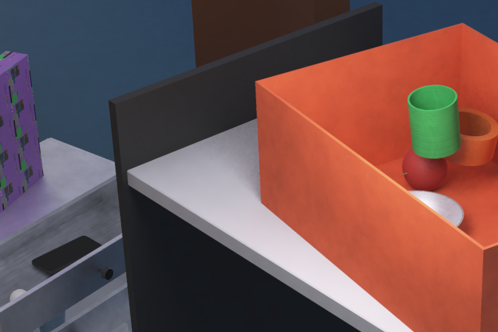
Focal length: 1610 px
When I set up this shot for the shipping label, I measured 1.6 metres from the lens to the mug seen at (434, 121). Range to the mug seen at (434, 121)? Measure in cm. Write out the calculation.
Distance = 160.0 cm (given)
No estimate is needed, so the answer is 160.0 cm.
